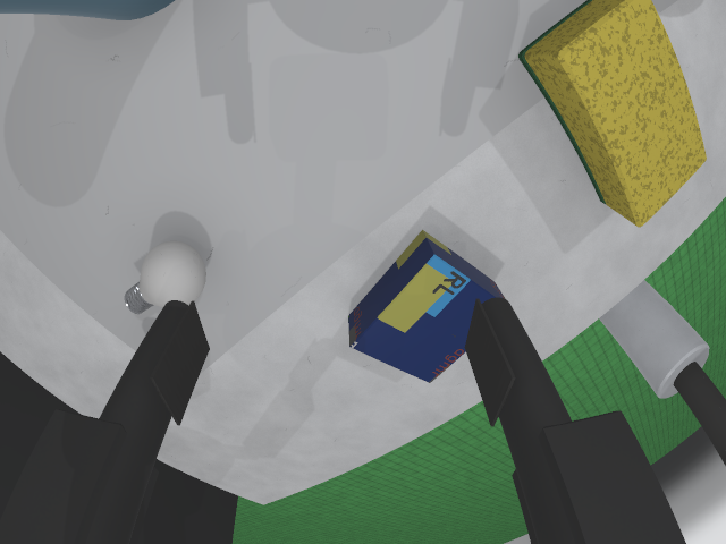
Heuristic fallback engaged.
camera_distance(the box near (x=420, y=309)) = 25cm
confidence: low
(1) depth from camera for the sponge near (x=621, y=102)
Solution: approximately 12cm
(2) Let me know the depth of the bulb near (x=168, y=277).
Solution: approximately 16.1cm
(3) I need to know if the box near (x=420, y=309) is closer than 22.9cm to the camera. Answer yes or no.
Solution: yes
